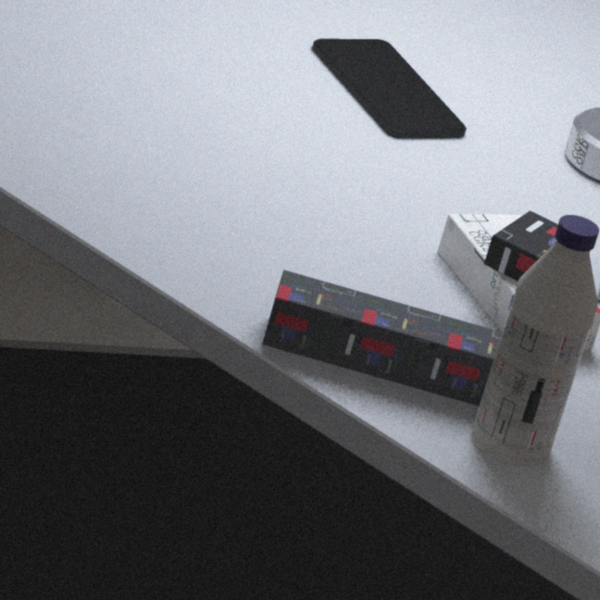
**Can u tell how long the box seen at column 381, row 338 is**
roughly 0.17 meters

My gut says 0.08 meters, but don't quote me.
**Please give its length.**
roughly 0.17 meters

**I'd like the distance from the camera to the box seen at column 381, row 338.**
roughly 3.29 meters

